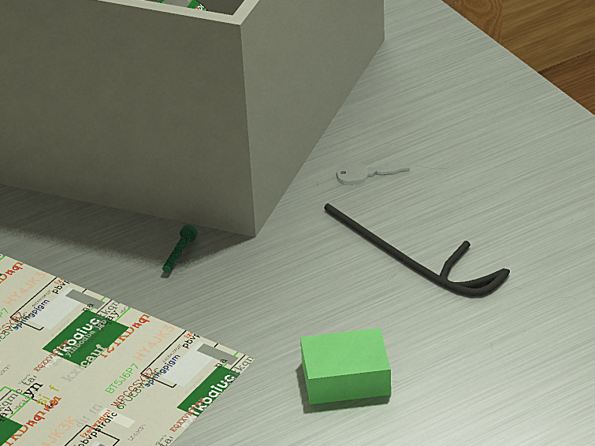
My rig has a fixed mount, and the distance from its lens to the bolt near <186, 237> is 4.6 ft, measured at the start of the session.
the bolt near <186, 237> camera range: 4.6 ft
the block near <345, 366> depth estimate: 4.2 ft
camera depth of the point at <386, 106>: 5 ft
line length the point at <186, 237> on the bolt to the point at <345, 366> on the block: 0.6 ft
